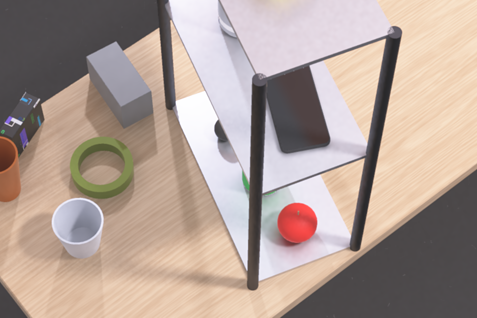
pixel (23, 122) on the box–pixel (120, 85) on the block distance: 0.17 metres
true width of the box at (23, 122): 0.08 metres
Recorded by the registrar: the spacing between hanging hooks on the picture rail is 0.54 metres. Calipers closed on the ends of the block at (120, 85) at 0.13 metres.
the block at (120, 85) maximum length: 0.13 metres
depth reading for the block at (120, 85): 2.15 metres
